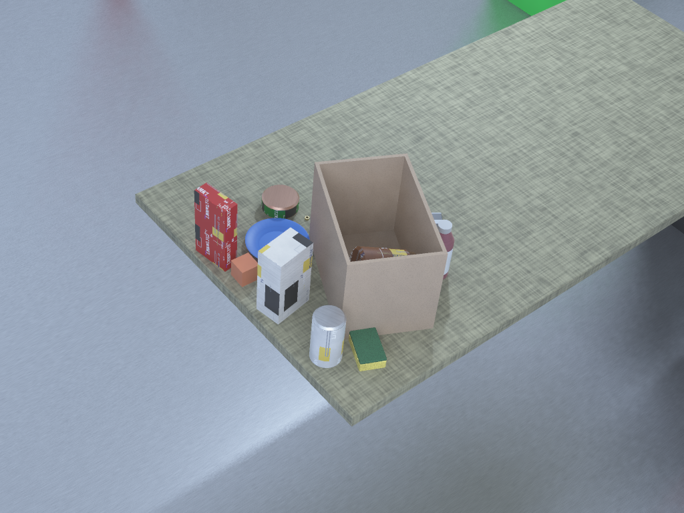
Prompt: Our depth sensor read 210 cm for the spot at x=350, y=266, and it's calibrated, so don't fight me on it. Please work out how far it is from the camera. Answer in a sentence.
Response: The stated value is 210 cm.

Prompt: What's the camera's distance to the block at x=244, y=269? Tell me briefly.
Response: 231 cm from the camera.

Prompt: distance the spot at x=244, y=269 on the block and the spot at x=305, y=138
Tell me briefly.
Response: 49 cm

